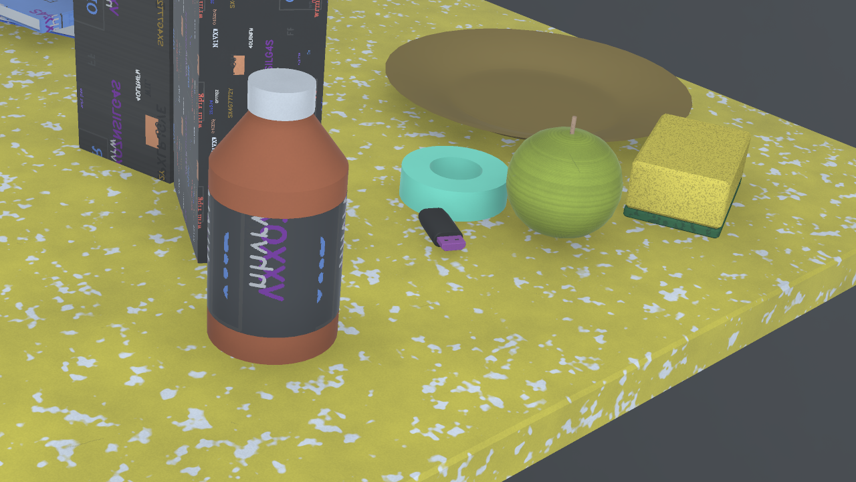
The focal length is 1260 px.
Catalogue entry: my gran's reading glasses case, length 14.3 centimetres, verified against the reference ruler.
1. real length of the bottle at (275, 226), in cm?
13.7
